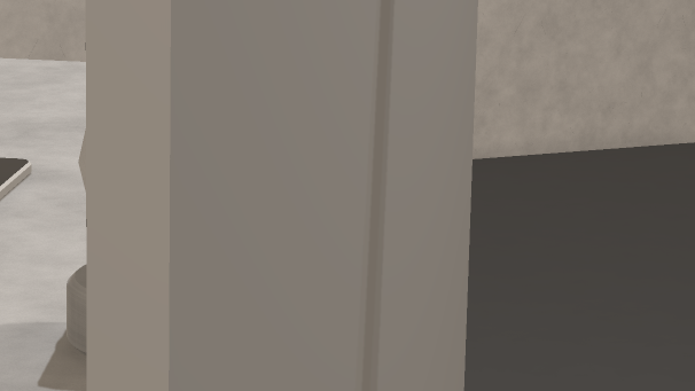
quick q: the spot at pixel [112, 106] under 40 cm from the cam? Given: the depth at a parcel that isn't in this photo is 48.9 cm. No.
